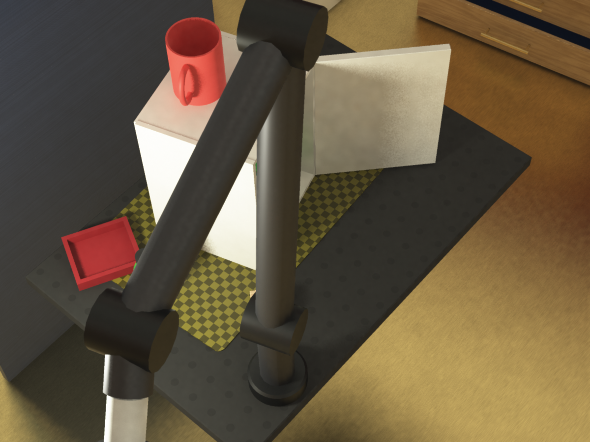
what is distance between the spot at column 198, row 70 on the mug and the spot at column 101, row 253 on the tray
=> about 42.6 centimetres
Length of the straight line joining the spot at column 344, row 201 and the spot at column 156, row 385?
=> about 47.2 centimetres
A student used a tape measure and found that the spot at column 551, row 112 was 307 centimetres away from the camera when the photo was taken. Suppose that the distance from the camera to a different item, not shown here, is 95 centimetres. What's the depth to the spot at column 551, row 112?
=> 307 centimetres
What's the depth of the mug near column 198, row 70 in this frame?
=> about 160.5 centimetres
